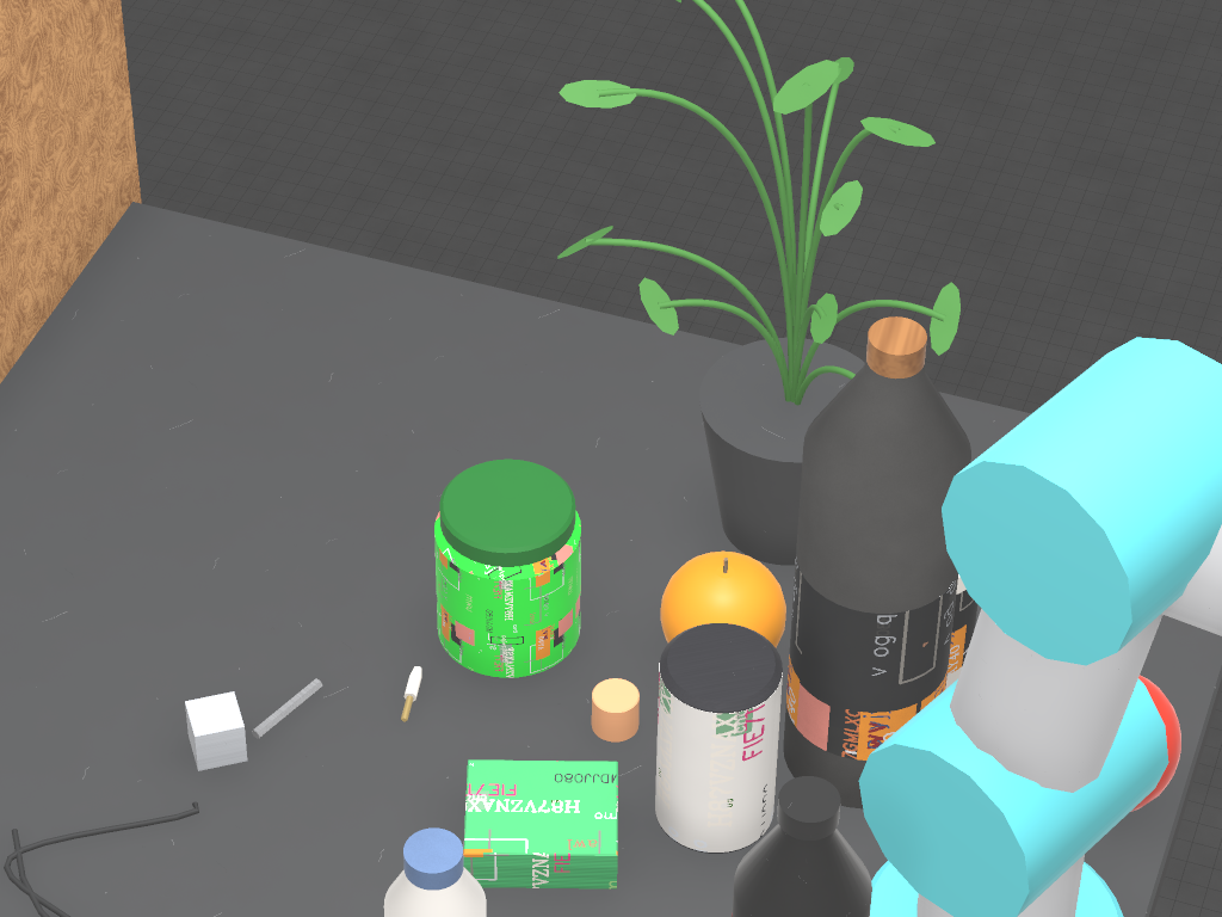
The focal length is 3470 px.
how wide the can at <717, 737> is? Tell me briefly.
The width across the can at <717, 737> works out to 0.06 meters.

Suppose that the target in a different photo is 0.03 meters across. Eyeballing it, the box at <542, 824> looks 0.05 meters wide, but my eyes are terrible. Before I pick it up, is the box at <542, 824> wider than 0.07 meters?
Yes

